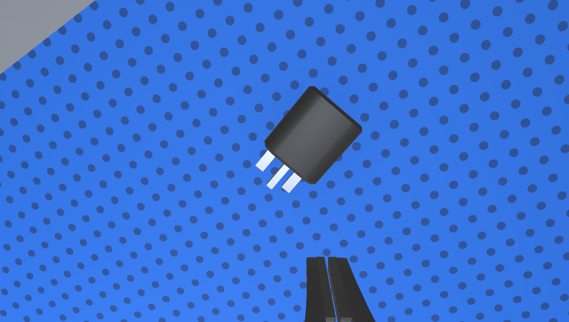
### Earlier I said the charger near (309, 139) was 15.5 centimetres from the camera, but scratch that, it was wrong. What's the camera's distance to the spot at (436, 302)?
24 centimetres.

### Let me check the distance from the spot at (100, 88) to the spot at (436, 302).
27.6 centimetres.

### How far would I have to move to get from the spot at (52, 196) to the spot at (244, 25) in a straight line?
18.4 centimetres.

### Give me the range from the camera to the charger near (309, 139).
18.4 centimetres.

